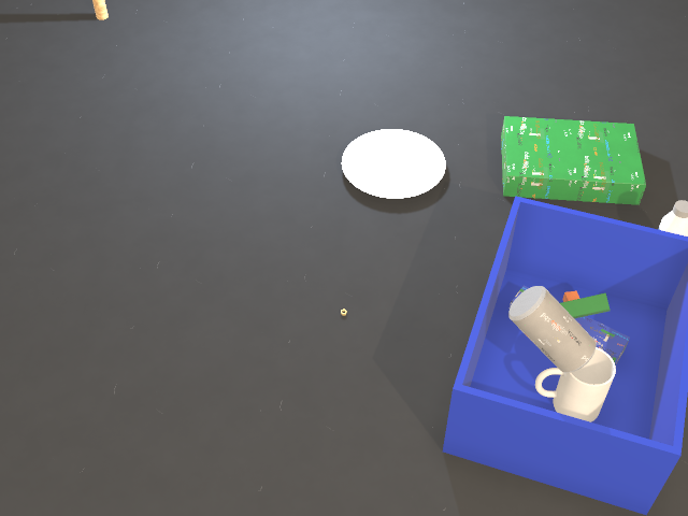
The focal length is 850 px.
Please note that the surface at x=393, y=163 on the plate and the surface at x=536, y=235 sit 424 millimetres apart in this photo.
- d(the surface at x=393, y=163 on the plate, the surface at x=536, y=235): 424 millimetres
